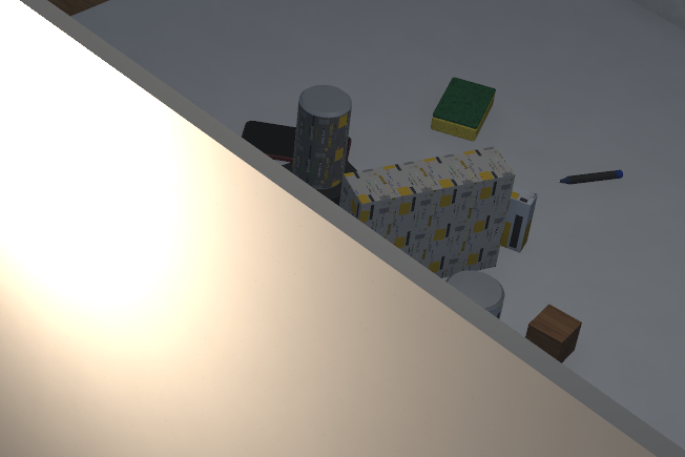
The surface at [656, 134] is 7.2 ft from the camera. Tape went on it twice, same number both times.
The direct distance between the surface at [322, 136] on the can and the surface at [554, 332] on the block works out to 1.2 ft.
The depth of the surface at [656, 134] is 7.2 ft.
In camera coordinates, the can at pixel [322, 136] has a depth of 6 ft.
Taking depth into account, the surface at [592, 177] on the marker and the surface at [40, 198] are 2.9 ft apart.
